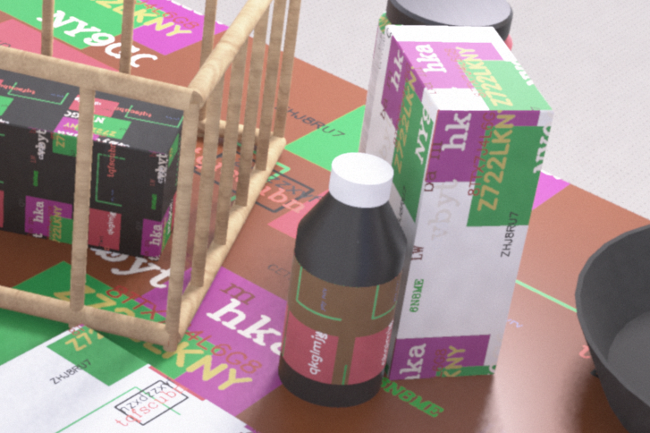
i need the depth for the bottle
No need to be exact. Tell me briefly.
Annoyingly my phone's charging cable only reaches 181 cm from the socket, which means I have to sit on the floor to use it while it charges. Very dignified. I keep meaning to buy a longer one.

79 cm from the camera.

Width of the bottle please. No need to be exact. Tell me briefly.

Somewhere near 5 cm.

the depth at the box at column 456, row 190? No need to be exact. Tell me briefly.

80 cm from the camera.

